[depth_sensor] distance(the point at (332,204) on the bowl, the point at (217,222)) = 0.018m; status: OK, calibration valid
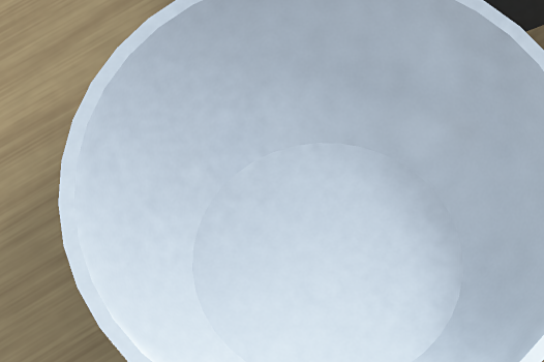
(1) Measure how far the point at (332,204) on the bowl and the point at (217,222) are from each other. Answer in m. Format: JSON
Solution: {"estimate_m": 0.018}
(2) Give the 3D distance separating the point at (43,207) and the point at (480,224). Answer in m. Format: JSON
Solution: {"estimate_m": 0.068}
